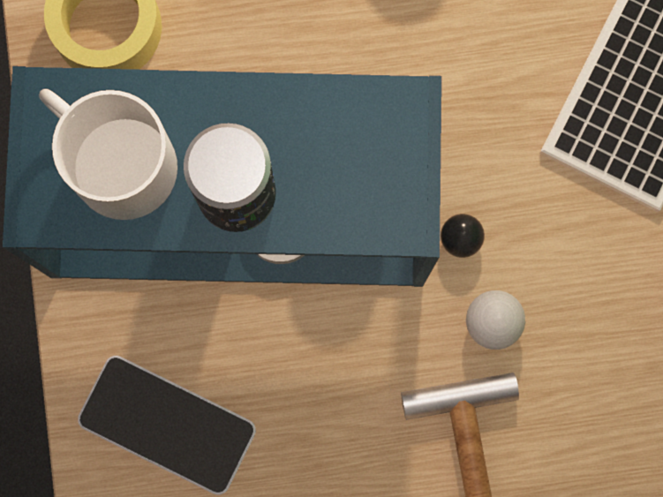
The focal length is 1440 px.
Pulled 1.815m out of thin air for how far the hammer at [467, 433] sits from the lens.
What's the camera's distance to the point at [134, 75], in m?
1.223m
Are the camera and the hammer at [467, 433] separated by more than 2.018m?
No
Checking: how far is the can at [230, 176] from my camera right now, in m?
1.086m
